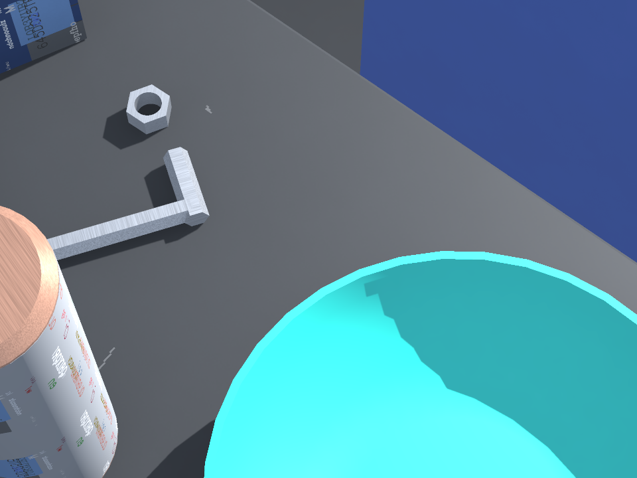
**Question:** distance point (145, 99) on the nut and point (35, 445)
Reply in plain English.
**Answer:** My estimate is 7.1 inches.

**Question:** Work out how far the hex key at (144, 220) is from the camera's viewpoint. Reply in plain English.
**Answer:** About 19.9 inches.

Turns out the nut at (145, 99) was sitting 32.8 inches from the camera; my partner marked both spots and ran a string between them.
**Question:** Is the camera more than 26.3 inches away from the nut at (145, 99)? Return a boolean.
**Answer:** True

